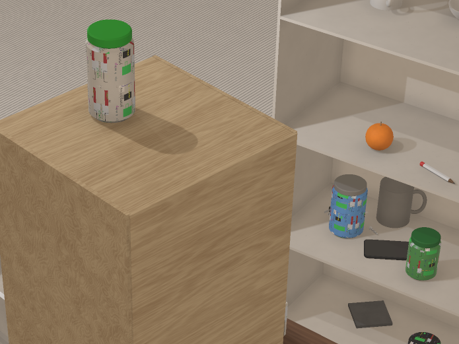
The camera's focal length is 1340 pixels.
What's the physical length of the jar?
0.5 feet
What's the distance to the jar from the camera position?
6 feet
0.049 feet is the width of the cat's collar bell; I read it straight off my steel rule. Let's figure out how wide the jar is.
0.2 feet
